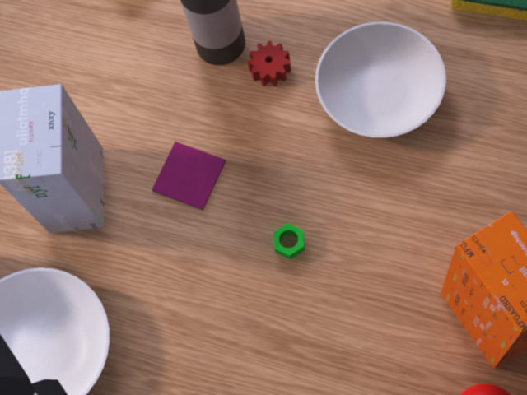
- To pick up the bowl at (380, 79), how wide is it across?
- Something like 143 millimeters.
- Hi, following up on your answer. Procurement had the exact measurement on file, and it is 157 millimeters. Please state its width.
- It's 157 millimeters, as stated.
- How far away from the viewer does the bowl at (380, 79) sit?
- The depth is 1184 millimeters.
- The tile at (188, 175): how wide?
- 70 millimeters wide.
